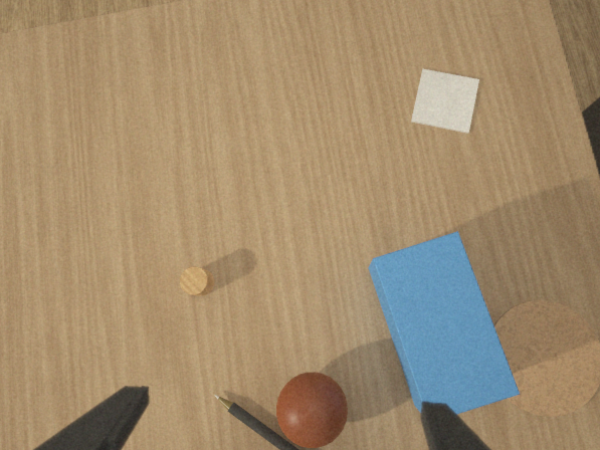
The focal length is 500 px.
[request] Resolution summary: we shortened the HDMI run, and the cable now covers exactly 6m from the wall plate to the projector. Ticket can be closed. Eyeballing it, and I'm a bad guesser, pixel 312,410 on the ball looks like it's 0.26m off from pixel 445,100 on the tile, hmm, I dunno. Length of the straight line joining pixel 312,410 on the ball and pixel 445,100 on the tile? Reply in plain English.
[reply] The distance is about 0.297m.
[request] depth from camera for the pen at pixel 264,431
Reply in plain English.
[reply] Around 0.42m.
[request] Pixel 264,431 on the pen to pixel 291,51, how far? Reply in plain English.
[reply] ~0.349m
